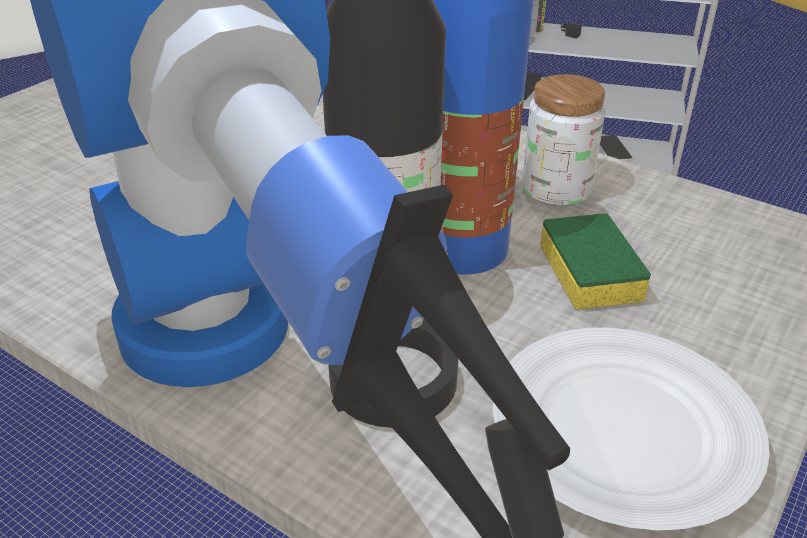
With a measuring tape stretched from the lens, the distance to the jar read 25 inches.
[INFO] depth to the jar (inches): 25
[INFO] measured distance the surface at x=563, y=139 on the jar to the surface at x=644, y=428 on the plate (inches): 10
